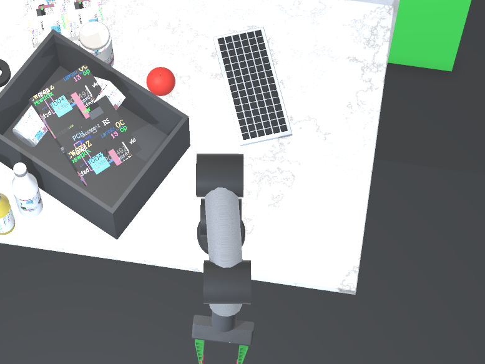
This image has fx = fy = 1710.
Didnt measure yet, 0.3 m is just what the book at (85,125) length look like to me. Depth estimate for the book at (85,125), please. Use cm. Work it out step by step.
True size: about 23.7 cm
Opposite edges: (57, 82), (113, 167)
Apparent size = sqrt((113 - 57)^2 + (167 - 82)^2) = 102 px
Depth = focal length * true size / apparent size = 1710 * 23.7 / 102 = 397.3 cm
